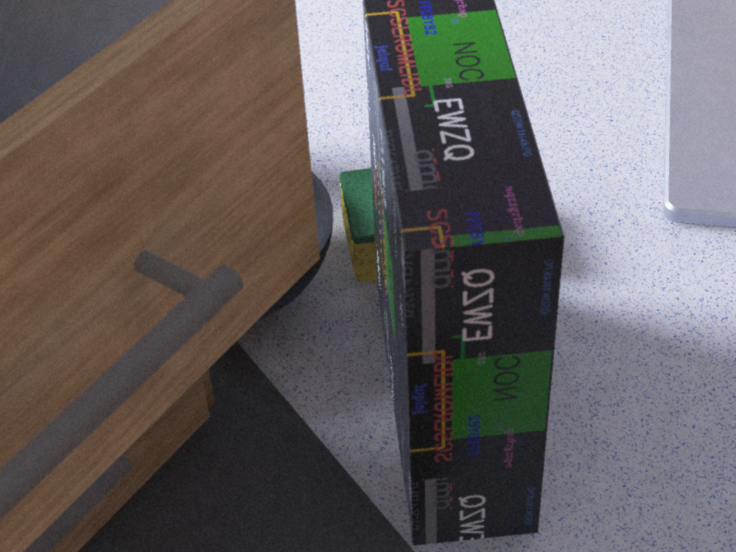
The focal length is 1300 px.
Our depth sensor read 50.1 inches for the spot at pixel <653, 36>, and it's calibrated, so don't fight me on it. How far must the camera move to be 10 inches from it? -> 40.1 inches
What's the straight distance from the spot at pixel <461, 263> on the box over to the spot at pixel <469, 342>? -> 2.5 inches
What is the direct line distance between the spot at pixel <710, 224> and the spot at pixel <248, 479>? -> 17.4 inches
